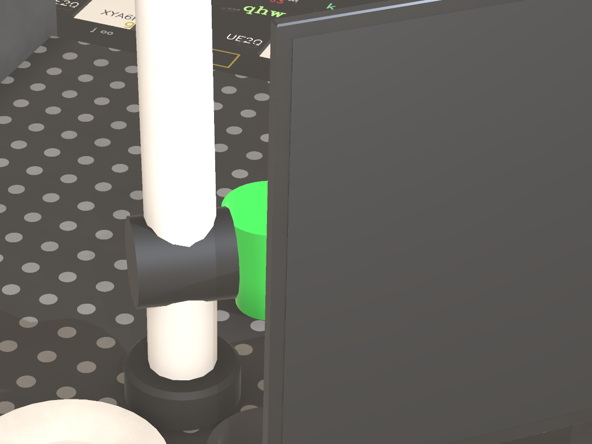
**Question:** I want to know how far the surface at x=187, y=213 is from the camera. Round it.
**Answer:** The range from the camera to the surface at x=187, y=213 is 51 in.

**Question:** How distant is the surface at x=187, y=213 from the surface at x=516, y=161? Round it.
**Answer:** In the real scene, the surface at x=516, y=161 and the surface at x=187, y=213 are separated by 12 in, point to point.

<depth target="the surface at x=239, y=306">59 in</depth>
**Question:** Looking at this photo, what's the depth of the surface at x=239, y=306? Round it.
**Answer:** The surface at x=239, y=306 has a depth from the camera of 59 in.

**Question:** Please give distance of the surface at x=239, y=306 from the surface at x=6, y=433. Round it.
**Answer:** The vector from the surface at x=239, y=306 to the surface at x=6, y=433 has a length of 9 in.

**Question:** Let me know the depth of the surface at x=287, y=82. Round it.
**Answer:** The z-distance from the camera to the surface at x=287, y=82 is 39 in.

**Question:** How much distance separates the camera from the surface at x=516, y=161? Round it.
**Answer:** The surface at x=516, y=161 is at a depth of 42 in.

